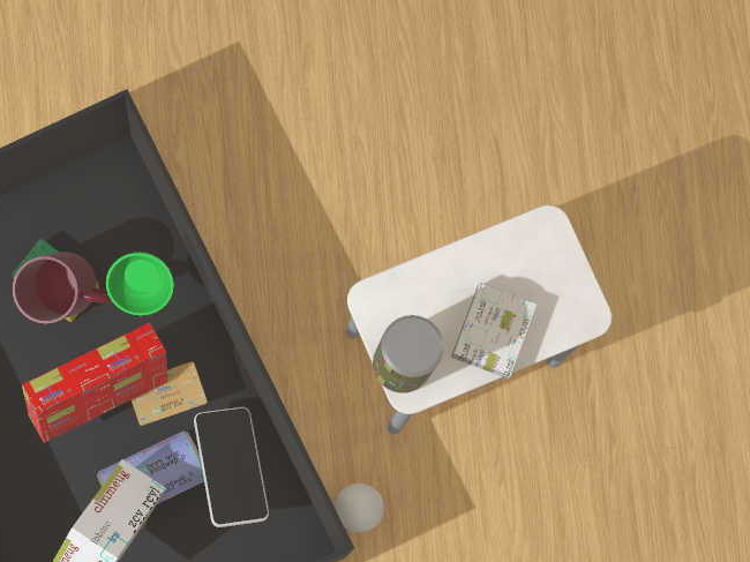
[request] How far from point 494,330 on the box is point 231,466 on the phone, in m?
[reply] Close to 0.38 m.
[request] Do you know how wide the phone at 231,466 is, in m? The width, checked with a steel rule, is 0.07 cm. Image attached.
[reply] About 0.07 m, going by the photo. Is 0.07 cm a typo?
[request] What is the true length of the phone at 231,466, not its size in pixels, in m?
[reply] 0.14 m.
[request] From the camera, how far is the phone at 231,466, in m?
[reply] Maybe 2.36 m.
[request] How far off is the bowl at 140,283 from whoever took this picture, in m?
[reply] I'd say 2.35 m.
